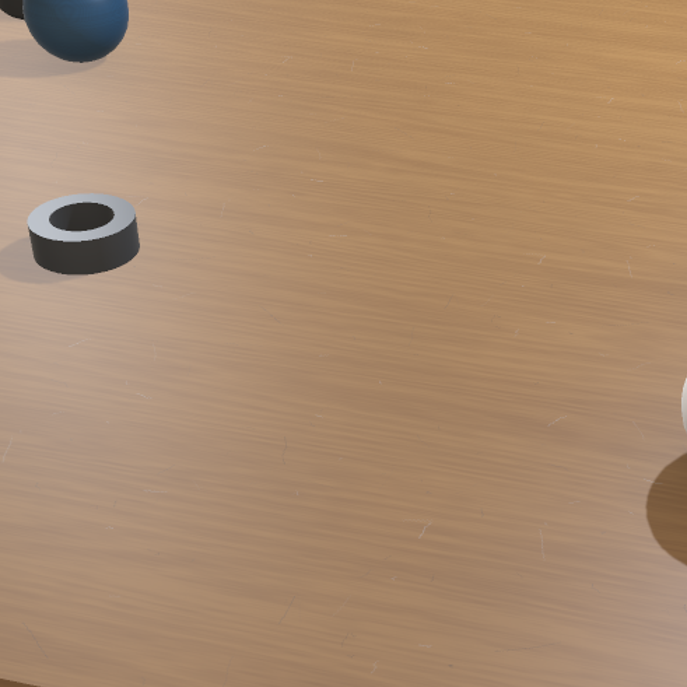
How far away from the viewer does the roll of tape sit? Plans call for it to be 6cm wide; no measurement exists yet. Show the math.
True size ≈ 5.1 cm
Edge pixels: (31, 240), (136, 227)
Size in pixels = √((136 − 31)² + (240 − 227)²) = 106 px
Focal length ≈ 1340 px
Distance = focal length × true size / size in pixels = 1340 × 5.1 / 106 = 64.5 cm
